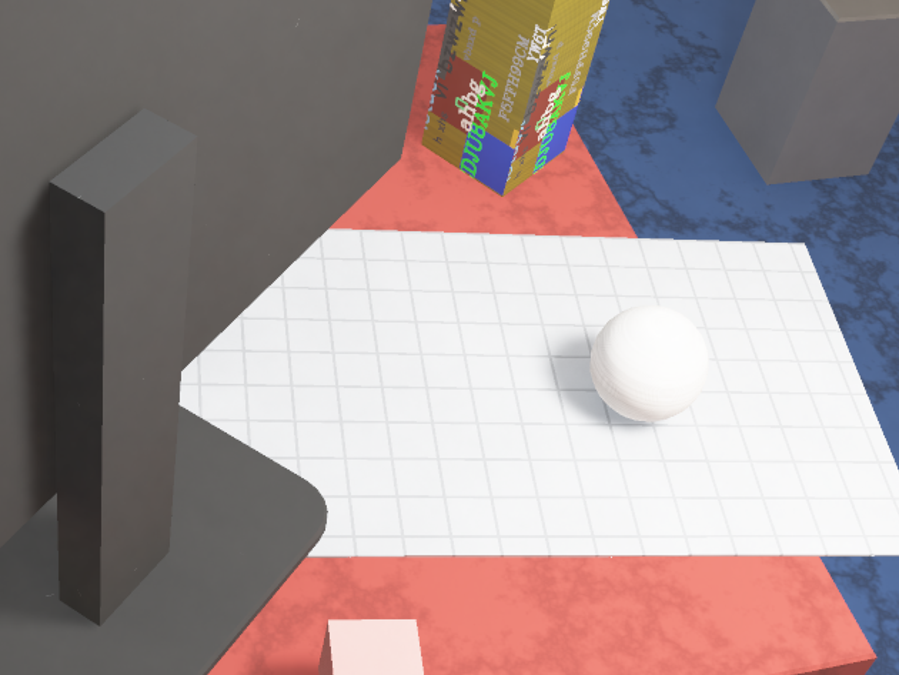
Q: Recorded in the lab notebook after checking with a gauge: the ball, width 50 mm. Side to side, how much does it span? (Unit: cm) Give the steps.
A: Physical size = 5.0 cm (your figure)
Answer: 5.0 cm
